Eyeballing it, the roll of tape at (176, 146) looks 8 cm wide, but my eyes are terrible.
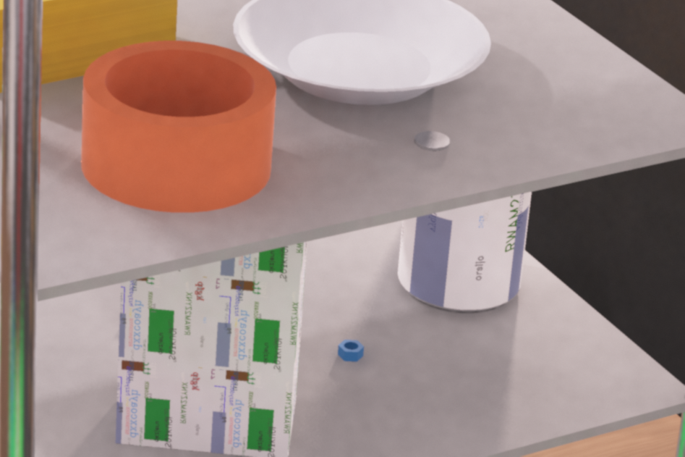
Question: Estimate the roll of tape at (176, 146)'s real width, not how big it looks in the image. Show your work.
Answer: Distance ≈ 134.3 cm
Opposite edges: (82, 123), (272, 130)
Span in pixels = √((272 - 82)² + (130 - 123)²) = 190 px
Focal length ≈ 2670 px
Physical span = distance × span in pixels / focal length = 134.3 × 190 / 2670 = 9.6 cm
